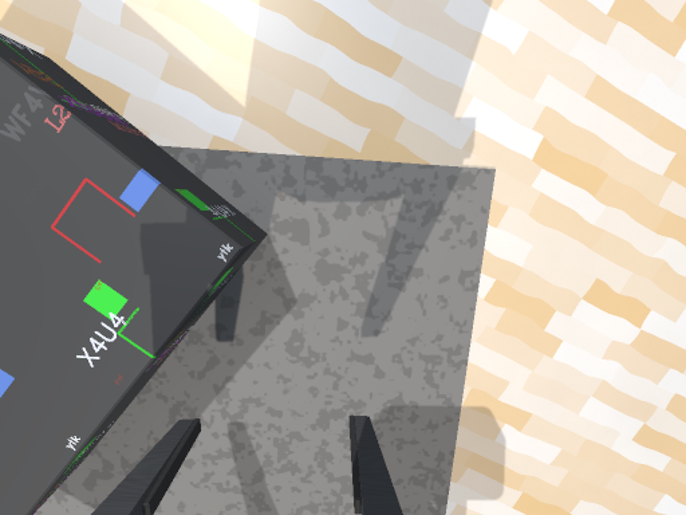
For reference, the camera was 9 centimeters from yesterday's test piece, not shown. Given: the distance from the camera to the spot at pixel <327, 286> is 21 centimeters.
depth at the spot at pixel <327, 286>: 21 centimeters
